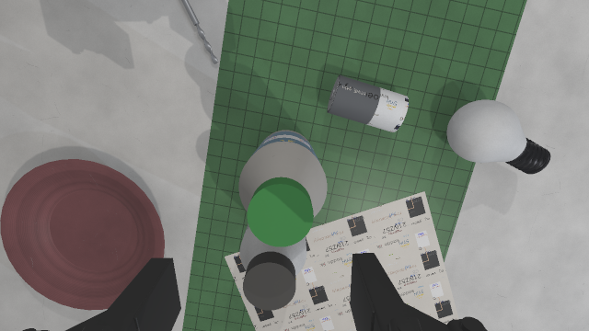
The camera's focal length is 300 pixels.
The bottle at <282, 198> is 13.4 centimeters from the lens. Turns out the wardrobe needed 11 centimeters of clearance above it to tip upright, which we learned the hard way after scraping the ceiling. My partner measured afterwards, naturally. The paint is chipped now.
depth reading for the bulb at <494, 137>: 23.2 centimeters
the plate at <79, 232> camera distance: 29.5 centimeters
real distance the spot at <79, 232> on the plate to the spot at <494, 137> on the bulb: 38.1 centimeters
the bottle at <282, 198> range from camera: 13.4 centimeters
